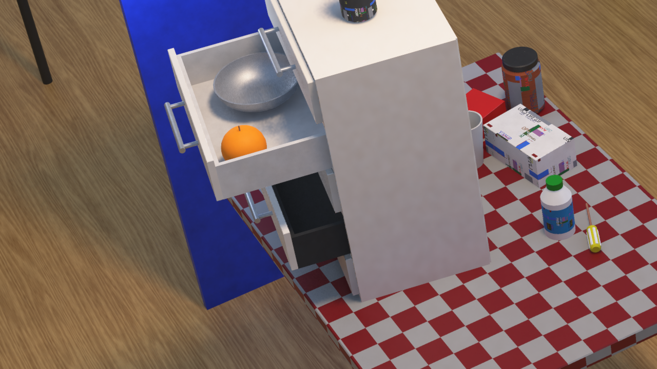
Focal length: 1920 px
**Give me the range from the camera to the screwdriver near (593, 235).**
3.43 m

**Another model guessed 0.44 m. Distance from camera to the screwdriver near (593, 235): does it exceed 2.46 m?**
yes

